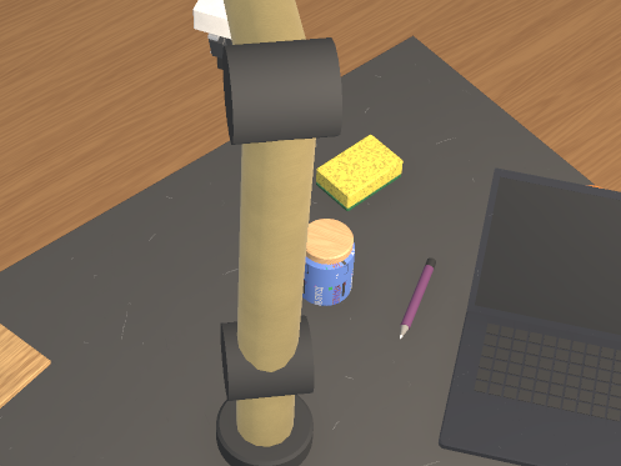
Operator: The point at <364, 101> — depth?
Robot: 2.47 meters
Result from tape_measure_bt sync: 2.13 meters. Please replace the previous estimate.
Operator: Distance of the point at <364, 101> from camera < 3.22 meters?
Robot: Yes
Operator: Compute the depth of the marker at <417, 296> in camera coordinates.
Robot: 1.92 meters
